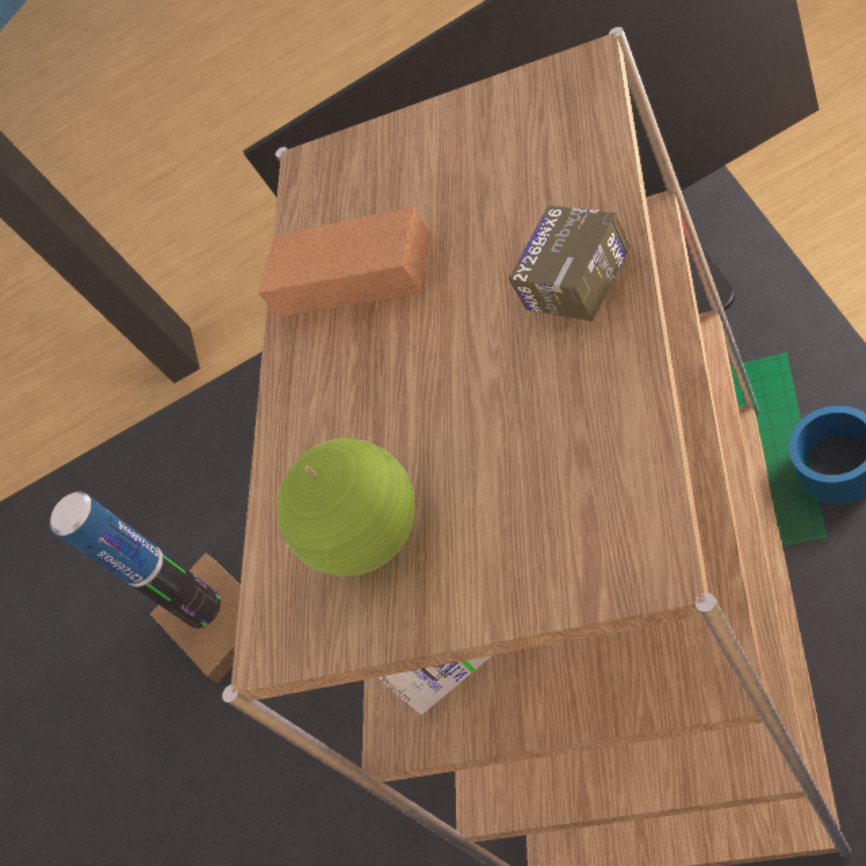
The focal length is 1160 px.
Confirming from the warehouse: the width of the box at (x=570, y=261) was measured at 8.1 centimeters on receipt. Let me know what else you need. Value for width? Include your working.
True size = 8.1 cm (from the question)
Answer: 8.1 cm
